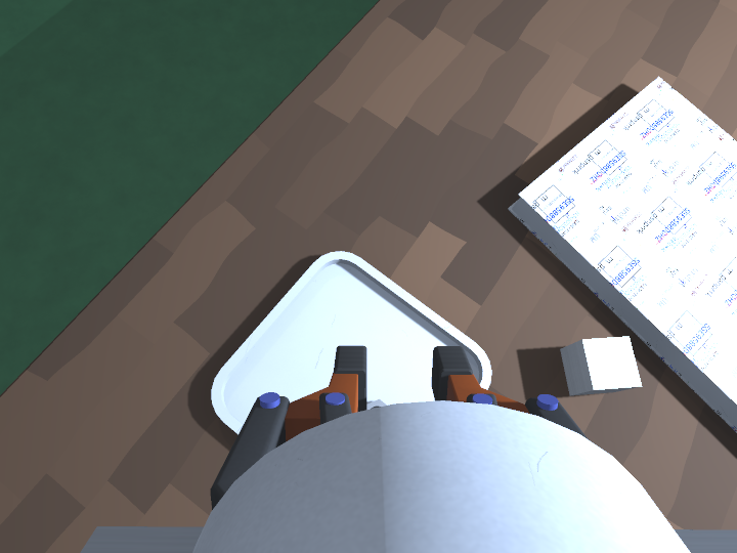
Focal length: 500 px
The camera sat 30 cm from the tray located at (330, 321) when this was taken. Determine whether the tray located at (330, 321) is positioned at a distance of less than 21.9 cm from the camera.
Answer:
nope
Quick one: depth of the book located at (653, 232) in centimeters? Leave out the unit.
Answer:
31.8
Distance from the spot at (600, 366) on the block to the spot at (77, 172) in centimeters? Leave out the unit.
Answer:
126.6
